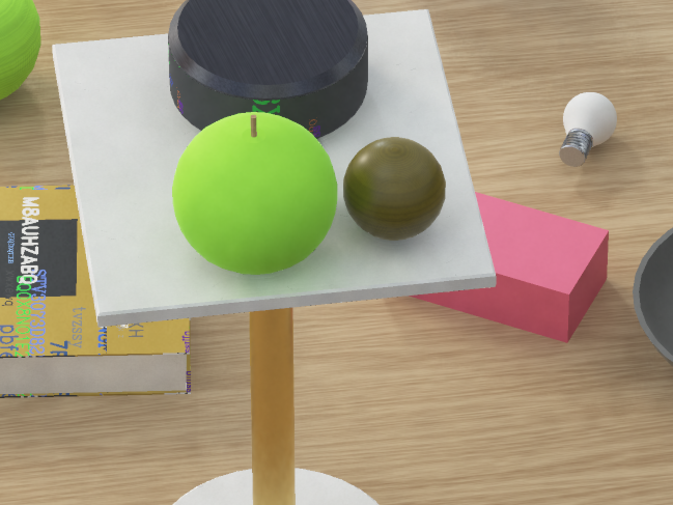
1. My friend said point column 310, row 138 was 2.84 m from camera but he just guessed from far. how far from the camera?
2.14 m
